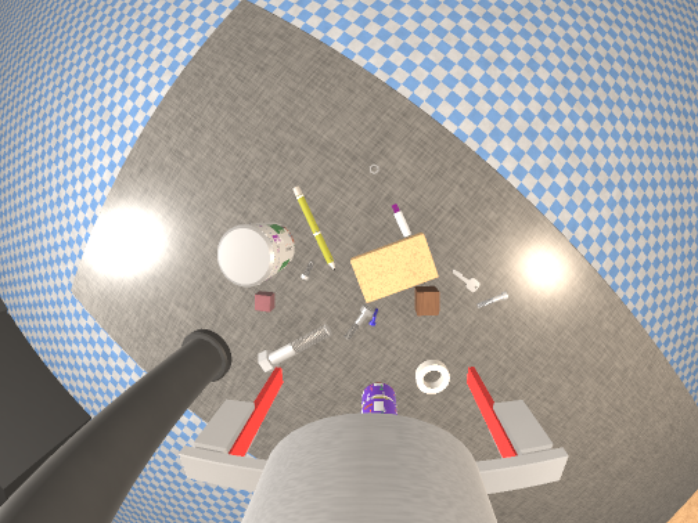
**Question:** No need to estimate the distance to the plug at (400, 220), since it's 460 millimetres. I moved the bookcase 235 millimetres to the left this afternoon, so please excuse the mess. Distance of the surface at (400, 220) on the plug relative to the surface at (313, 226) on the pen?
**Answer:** about 122 millimetres

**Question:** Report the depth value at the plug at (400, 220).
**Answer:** 460 millimetres

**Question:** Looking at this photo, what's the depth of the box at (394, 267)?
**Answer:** about 455 millimetres

